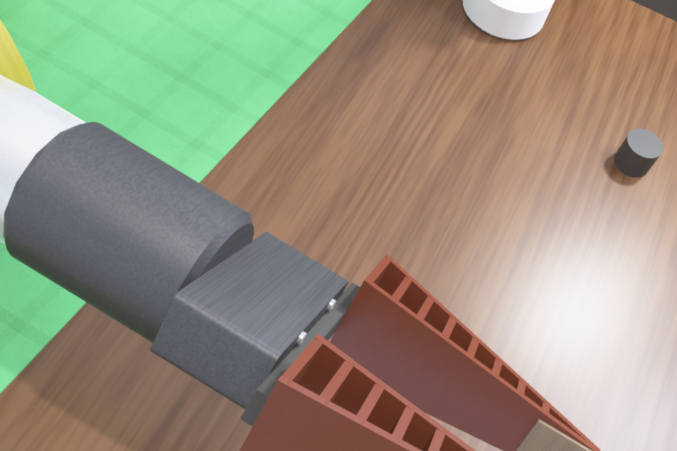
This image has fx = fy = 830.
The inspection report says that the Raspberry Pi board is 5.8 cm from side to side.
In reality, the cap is 2.7 cm wide.
